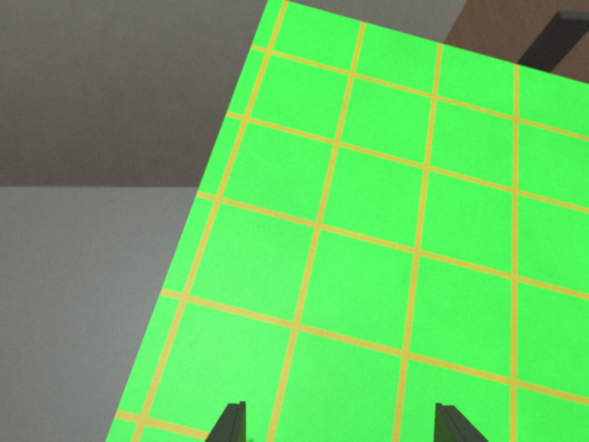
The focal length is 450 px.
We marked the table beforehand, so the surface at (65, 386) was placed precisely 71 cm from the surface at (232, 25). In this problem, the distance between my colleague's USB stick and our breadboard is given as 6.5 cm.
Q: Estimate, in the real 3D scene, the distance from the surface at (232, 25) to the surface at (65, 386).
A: 71 cm
